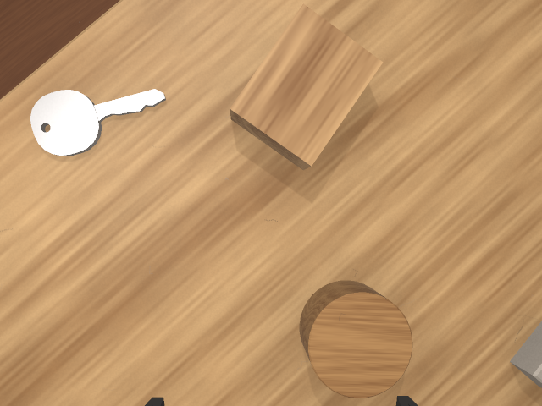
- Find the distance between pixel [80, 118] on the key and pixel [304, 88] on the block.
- Approx. 9.6 centimetres.
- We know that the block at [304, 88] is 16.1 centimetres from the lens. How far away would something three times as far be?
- 48.3 centimetres.
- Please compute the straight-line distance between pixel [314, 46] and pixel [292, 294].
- Approx. 10.7 centimetres.
